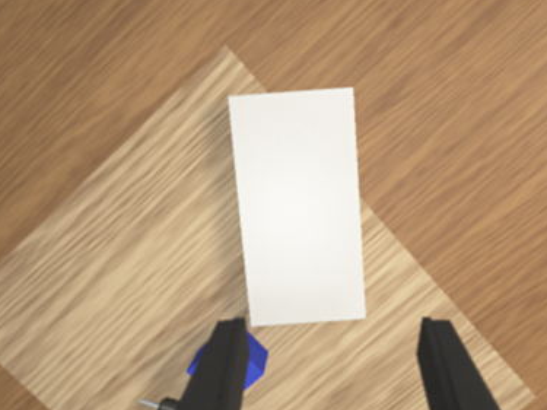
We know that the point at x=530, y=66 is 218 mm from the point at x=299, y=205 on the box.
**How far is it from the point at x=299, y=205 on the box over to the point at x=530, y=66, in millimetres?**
218 mm

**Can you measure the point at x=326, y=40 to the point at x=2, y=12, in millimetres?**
256 mm

